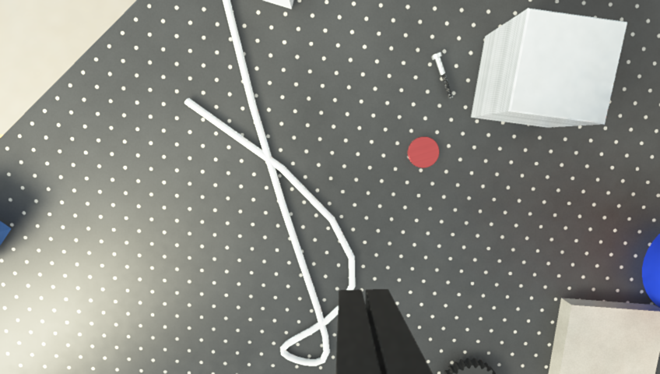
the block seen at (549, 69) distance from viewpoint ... 0.167 m
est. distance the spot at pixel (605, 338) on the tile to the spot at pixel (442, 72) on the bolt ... 0.192 m
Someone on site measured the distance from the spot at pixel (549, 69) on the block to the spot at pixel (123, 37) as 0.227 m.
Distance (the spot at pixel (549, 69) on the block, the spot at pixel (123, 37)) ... 0.227 m
